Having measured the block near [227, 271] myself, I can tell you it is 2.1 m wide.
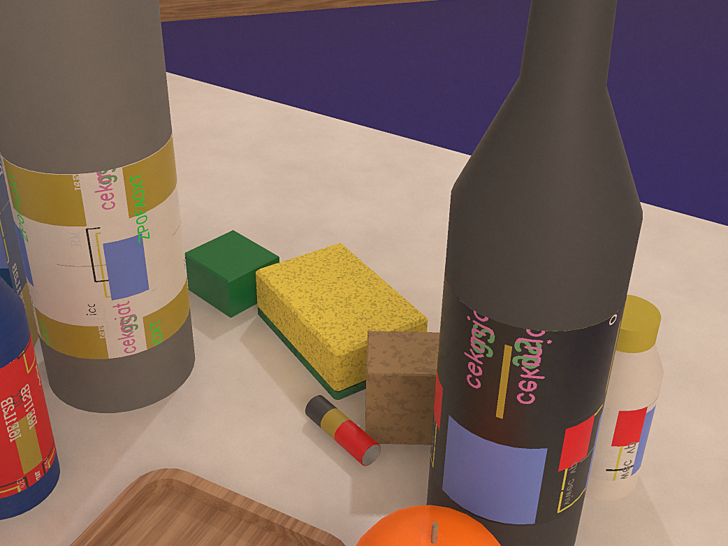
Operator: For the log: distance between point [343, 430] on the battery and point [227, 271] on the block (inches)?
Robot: 5.9 in
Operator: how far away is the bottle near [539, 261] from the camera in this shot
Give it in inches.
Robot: 13 in
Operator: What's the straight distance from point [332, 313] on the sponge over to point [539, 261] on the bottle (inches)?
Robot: 9.1 in
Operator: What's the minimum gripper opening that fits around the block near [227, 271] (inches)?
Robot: It looks closer to 2.1 in, so I'd double-check that 2.1 m.
